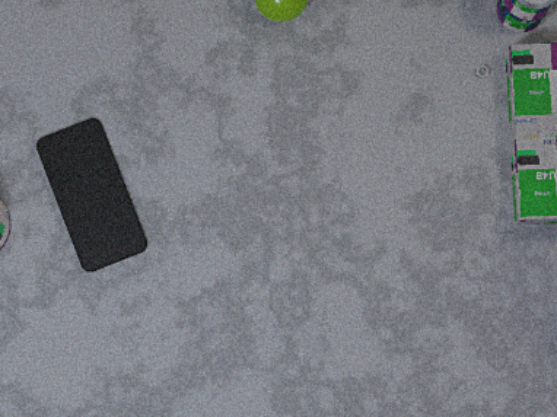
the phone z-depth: 2.27 meters.
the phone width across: 0.07 meters.
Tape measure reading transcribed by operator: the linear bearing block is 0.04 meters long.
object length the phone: 0.15 meters.
